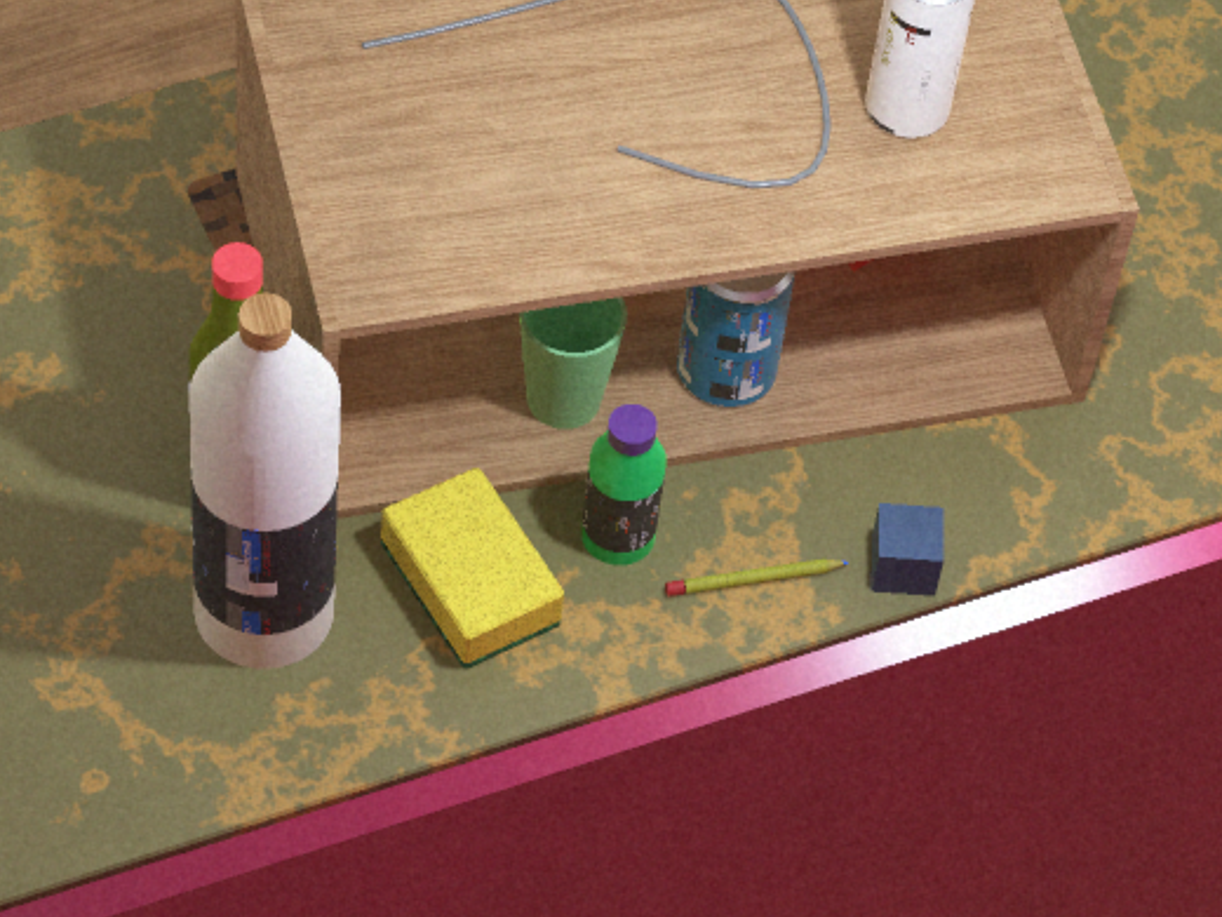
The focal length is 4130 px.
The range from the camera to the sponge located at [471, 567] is 2.58 metres.
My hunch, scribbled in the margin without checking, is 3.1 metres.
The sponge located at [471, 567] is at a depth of 2.58 metres.
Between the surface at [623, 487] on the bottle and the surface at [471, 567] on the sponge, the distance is 0.11 metres.
